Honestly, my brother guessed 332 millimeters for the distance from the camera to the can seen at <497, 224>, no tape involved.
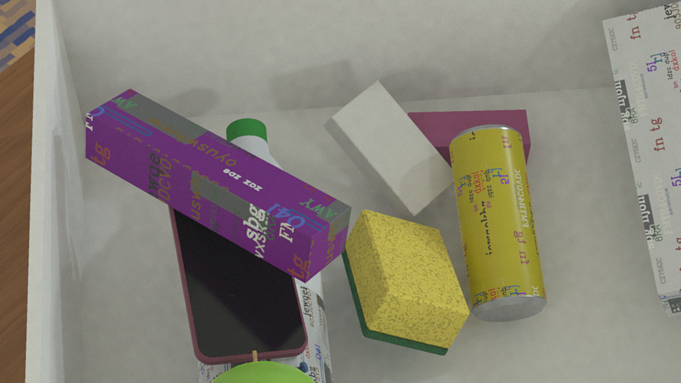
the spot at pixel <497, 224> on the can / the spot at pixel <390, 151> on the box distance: 101 millimeters
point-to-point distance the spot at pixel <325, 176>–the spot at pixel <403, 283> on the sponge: 173 millimeters
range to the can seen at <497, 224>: 957 millimeters
